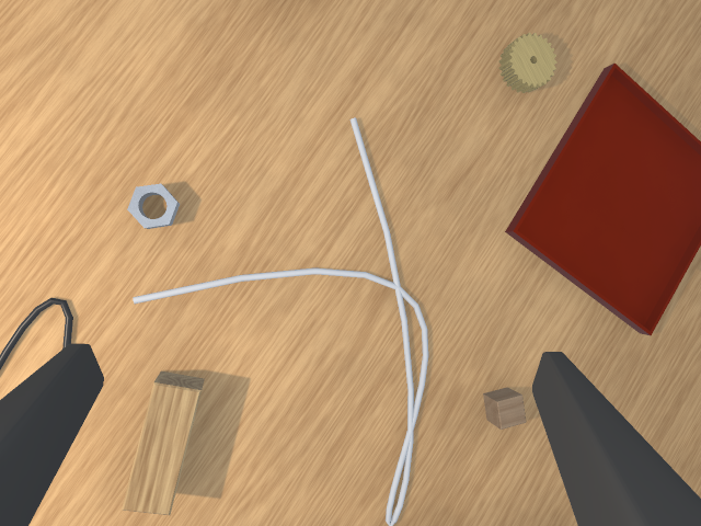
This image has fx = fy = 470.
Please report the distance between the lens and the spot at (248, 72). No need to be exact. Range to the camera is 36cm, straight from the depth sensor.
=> The camera is 36cm from the spot at (248, 72).
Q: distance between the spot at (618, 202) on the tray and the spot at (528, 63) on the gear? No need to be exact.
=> Straight line: 15cm.
